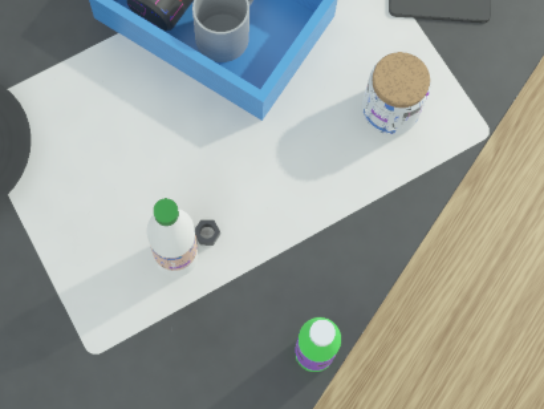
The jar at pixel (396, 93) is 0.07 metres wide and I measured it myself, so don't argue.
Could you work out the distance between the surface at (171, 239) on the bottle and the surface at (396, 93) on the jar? 0.31 metres
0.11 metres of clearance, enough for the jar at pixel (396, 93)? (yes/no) Yes.
